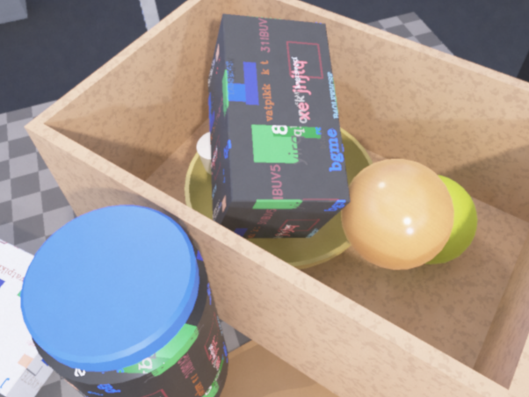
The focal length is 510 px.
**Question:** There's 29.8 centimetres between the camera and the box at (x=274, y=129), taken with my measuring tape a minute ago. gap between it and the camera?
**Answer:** 29.8 centimetres.

